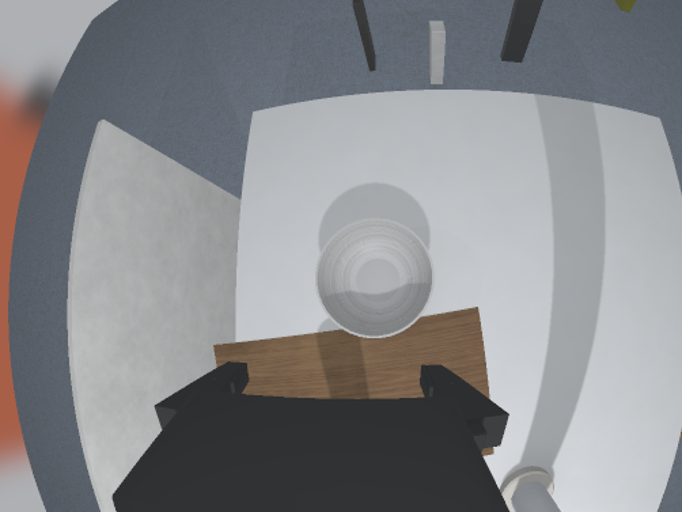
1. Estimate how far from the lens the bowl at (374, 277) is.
Depth: 0.44 m.
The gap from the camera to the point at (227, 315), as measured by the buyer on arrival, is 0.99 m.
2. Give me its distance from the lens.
0.99 m, as you mentioned.
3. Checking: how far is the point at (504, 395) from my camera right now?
It's 0.378 m away.
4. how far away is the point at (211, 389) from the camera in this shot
The depth is 0.112 m.
